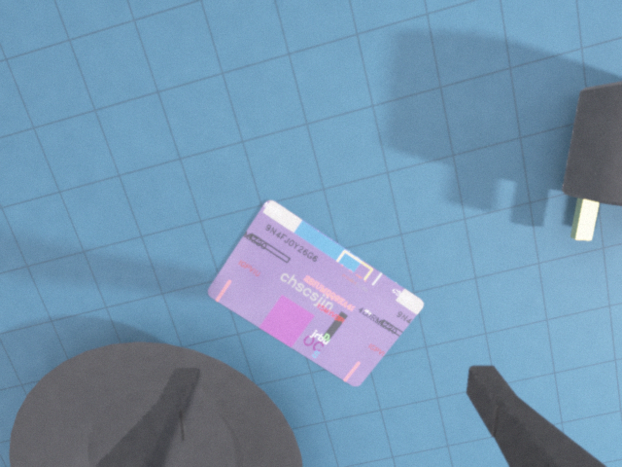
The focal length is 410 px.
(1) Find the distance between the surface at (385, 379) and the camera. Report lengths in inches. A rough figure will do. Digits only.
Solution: 8
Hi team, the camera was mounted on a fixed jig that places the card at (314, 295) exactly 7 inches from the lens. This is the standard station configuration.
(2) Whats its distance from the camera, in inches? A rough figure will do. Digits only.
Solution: 7
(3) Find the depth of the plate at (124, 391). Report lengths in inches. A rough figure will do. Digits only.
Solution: 7
